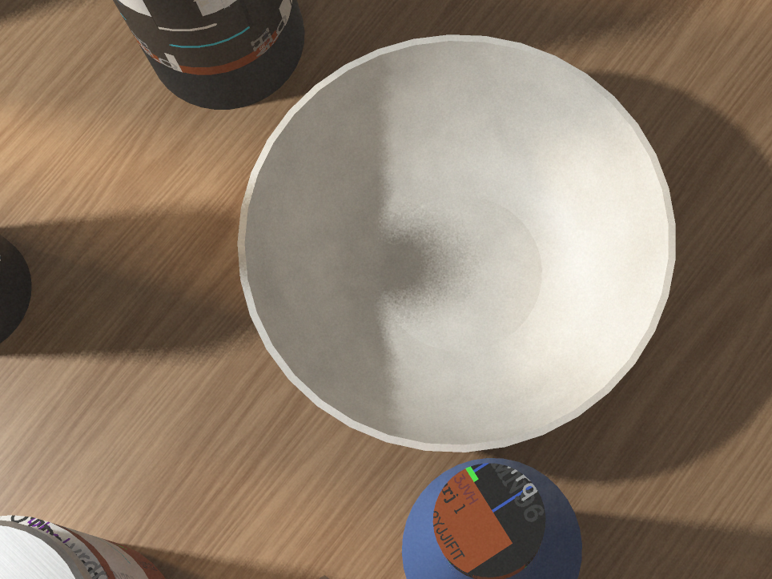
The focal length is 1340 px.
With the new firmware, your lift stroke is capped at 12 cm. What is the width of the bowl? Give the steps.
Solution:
Distance ≈ 55.5 cm
Edge pixels: (237, 243), (674, 243)
Span in the image = 674 − 237 = 437 px
Physical span = distance × span in the image ÷ focal length = 55.5 × 437 ÷ 1340 = 18.1 cm
